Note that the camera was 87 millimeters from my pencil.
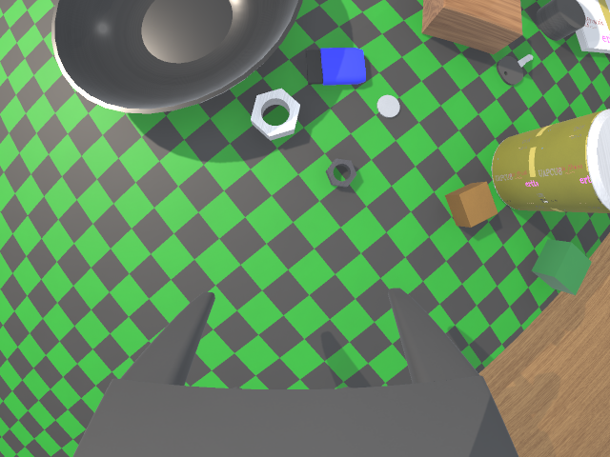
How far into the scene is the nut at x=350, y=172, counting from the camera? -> 271 millimeters
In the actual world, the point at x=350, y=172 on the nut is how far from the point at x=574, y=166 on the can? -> 156 millimeters
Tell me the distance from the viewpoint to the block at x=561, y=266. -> 259 millimeters
